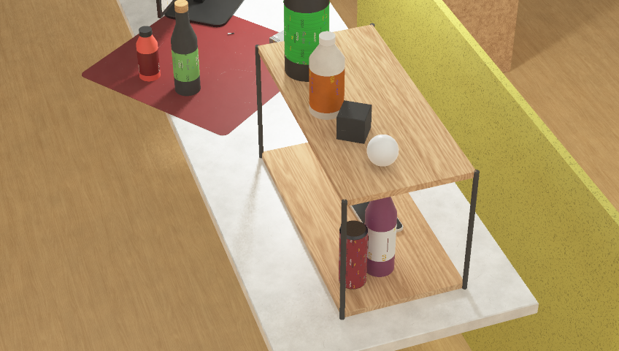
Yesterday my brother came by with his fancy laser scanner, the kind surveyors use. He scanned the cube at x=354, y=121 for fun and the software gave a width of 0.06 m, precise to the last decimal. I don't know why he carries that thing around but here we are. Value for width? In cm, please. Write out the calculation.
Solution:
True size = 6.0 cm (given)
So the width is 6.0 cm.
